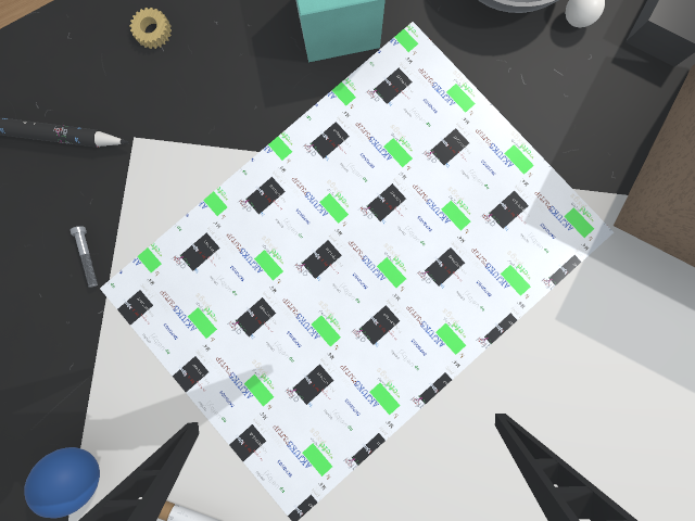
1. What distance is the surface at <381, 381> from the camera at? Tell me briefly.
Estimated at 294 millimeters.
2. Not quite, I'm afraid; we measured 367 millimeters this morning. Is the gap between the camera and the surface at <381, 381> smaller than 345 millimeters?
No
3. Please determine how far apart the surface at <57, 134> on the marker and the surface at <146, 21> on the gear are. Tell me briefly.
Straight line: 131 millimeters.
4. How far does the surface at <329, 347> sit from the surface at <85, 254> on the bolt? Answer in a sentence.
It comes to 228 millimeters.
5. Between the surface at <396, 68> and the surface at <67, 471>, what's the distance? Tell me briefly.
Straight line: 427 millimeters.
